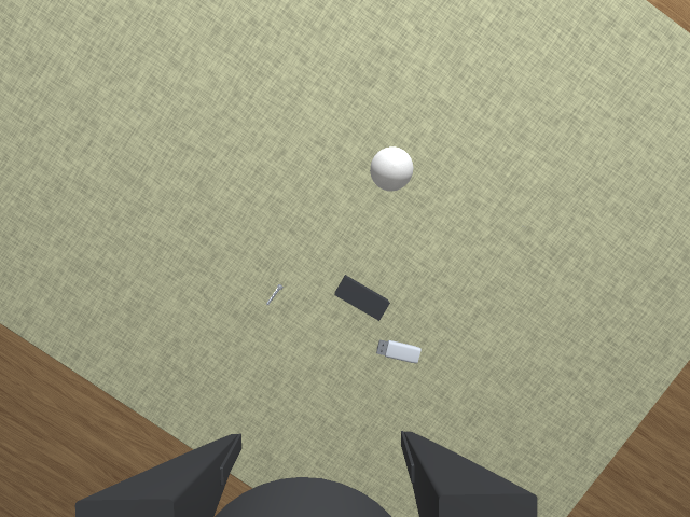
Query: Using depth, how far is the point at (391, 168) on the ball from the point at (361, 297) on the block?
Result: ~0.122 m
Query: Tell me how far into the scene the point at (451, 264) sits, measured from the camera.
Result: ~0.348 m
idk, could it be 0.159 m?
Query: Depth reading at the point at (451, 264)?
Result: ~0.348 m
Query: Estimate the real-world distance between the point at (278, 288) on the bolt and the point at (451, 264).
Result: ~0.174 m
